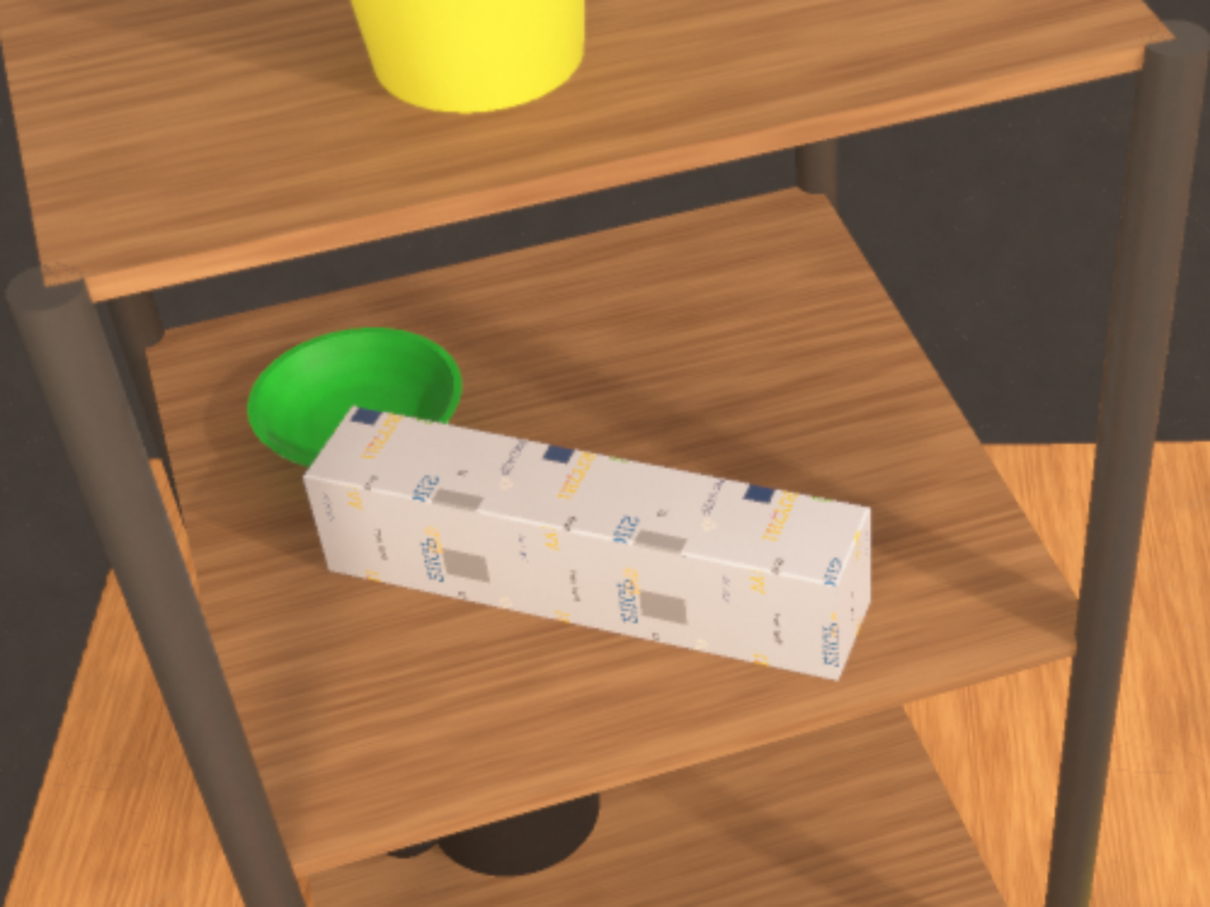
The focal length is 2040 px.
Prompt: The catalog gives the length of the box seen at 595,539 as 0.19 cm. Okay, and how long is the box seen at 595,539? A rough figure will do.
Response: Roughly 0.19 metres. The 0.19 cm figure must have the wrong number or unit.

